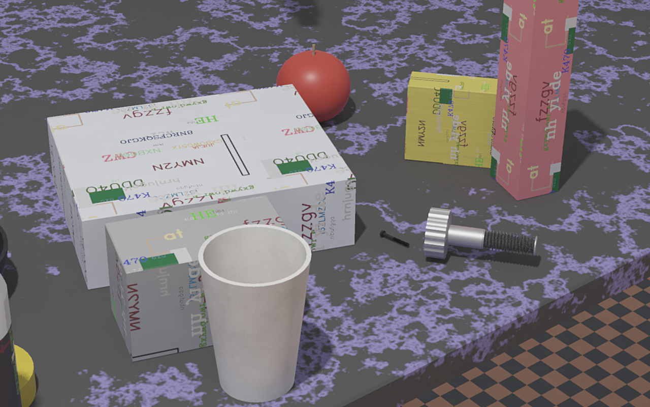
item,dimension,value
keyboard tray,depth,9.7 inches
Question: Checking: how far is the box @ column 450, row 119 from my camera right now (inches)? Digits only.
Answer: 48.4

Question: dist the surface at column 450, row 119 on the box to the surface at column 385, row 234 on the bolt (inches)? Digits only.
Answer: 5.5

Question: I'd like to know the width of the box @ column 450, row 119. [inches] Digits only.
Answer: 2.9

